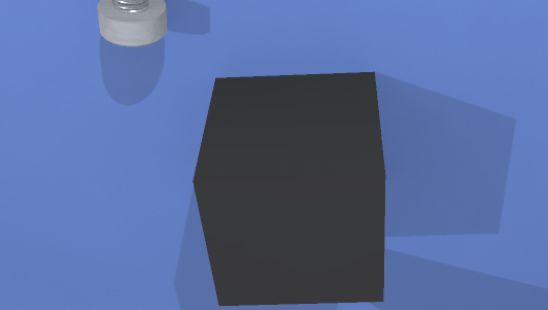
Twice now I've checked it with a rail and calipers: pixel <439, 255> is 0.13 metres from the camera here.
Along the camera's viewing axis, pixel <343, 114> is 0.098 metres out.
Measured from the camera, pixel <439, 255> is 0.13 metres away.
